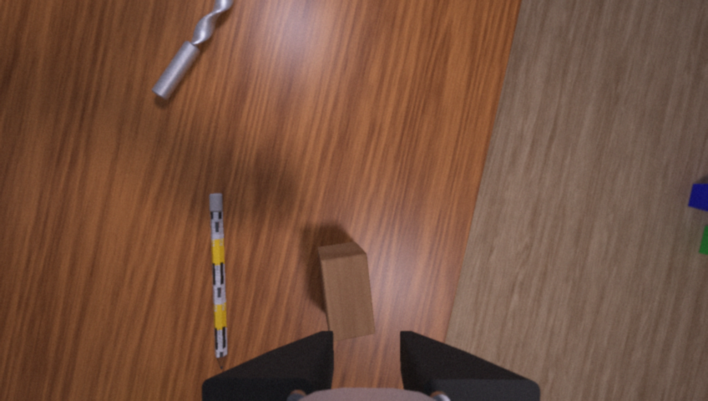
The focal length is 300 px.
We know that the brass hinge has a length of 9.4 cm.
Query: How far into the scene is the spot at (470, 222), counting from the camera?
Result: 27.4 cm
